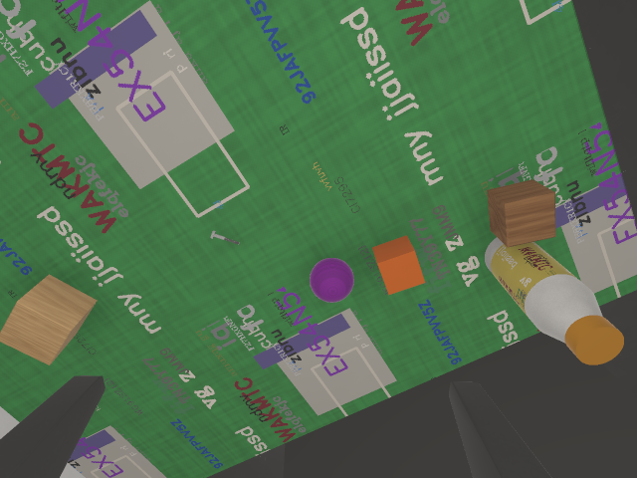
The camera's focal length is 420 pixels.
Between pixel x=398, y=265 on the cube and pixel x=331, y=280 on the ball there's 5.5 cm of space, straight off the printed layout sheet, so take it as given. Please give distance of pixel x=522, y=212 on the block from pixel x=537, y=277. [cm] 5
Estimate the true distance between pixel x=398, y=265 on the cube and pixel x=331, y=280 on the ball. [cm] 5.5
